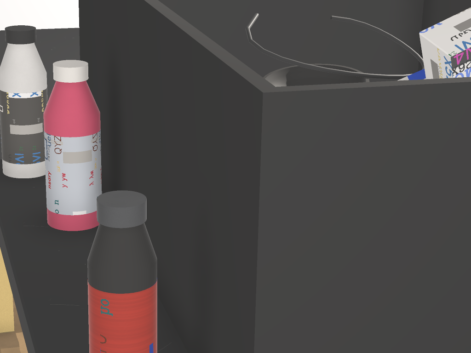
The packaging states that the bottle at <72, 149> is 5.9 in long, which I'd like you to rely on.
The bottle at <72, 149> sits 35.4 in from the camera.
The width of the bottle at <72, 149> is 1.9 in.
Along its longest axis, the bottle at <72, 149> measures 5.9 in.
